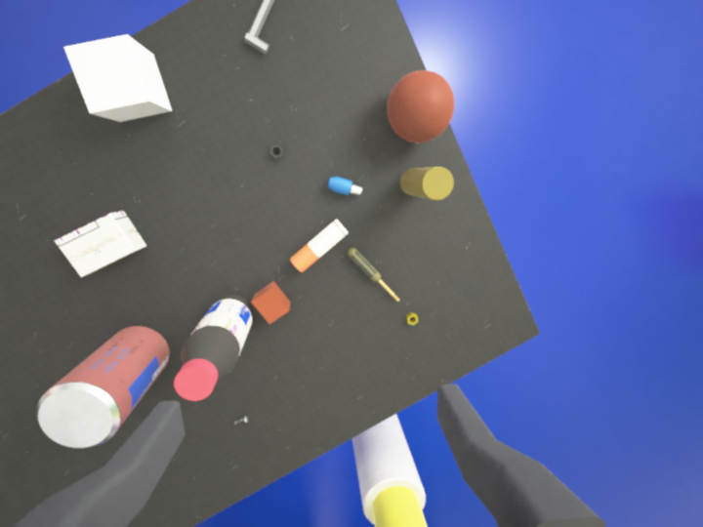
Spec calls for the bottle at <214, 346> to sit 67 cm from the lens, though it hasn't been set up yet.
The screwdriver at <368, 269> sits 41 cm from the camera.
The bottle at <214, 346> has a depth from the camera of 31 cm.
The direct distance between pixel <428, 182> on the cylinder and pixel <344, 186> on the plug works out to 10 cm.
